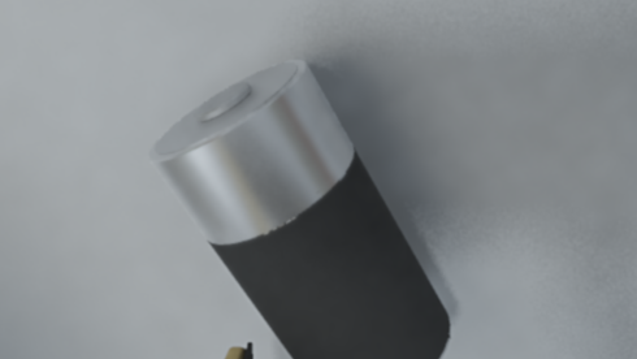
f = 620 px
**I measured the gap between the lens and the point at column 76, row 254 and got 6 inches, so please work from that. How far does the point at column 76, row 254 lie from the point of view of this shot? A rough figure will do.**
6 inches.

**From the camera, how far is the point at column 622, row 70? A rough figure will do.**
5 inches.

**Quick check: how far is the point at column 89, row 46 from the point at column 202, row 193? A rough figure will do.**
2 inches.

